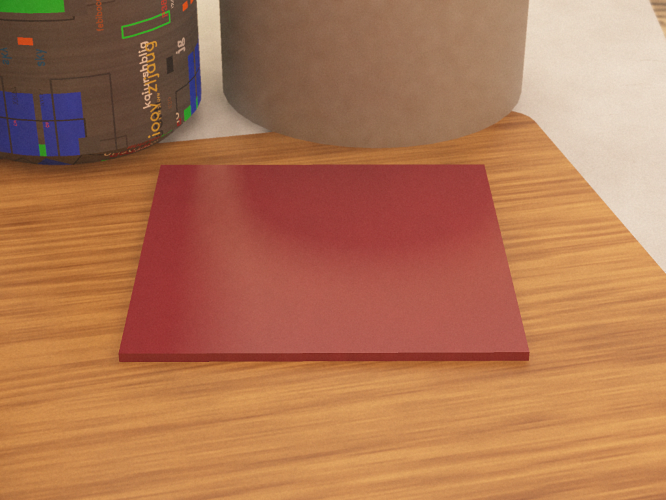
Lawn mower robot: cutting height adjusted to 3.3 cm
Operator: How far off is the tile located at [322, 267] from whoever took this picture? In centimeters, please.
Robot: 33.4 cm
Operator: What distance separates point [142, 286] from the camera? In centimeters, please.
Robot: 32.6 cm
